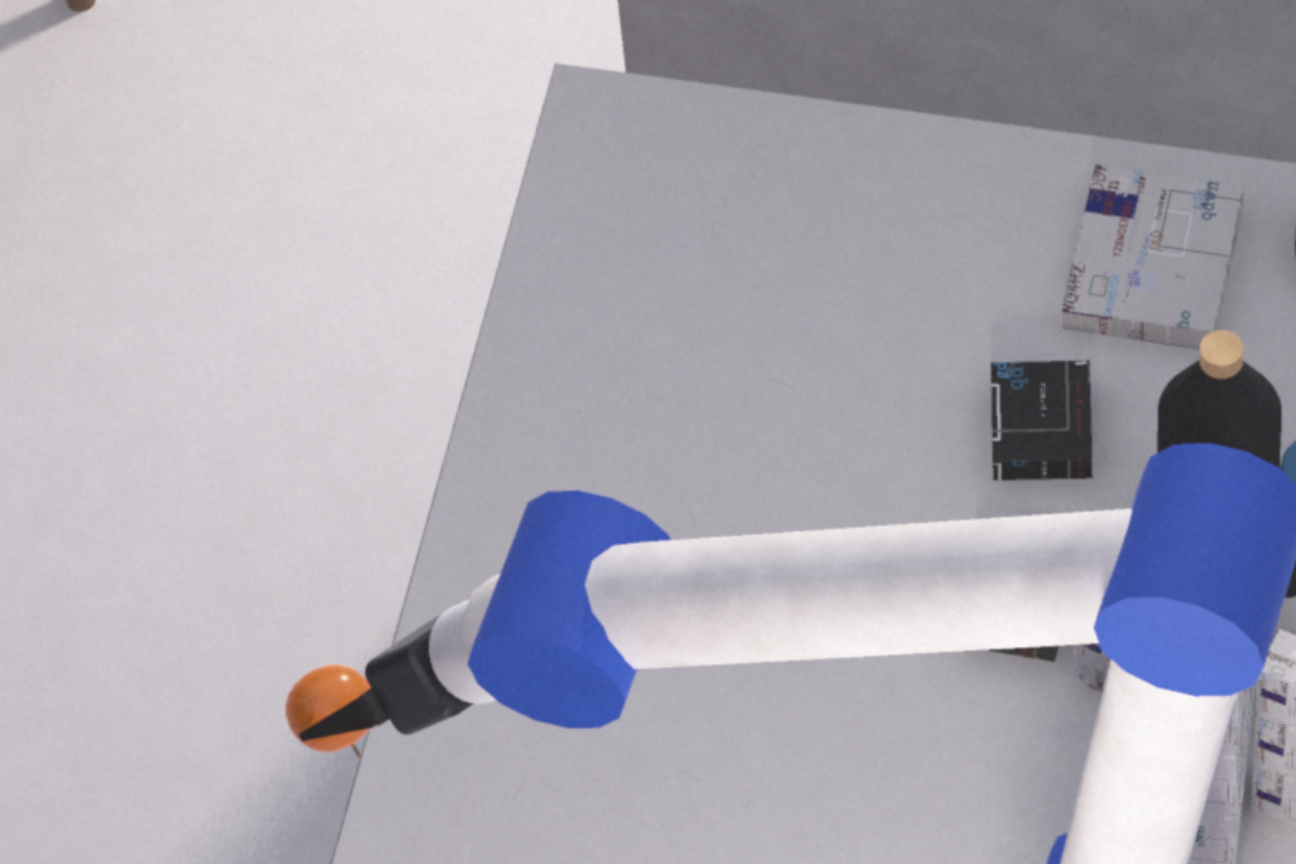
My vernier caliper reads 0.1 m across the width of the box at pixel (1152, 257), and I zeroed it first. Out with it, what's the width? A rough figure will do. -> 0.1 m
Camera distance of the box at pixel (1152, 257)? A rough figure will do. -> 3.8 m
